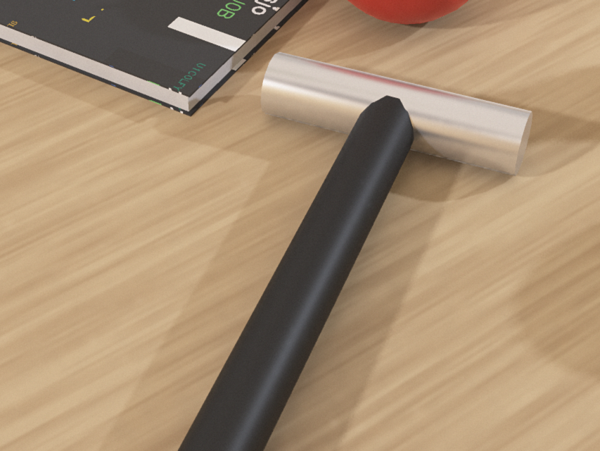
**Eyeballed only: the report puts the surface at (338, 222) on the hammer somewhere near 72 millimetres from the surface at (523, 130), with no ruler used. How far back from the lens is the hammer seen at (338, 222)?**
485 millimetres.

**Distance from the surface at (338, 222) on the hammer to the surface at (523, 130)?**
92 millimetres.

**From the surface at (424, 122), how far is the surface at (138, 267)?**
129 millimetres.

